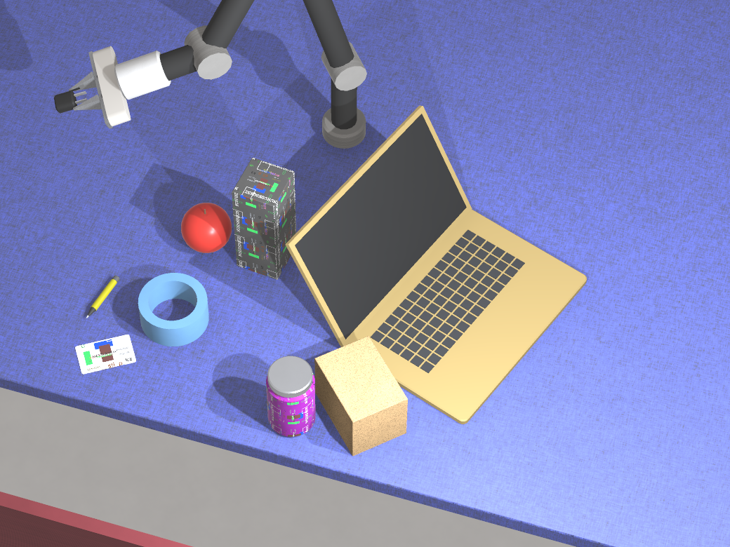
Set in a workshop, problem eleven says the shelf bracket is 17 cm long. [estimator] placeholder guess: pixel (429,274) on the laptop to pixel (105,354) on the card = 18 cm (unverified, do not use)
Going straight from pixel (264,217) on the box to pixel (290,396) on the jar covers 31 cm.
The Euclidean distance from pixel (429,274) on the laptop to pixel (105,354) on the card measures 52 cm.
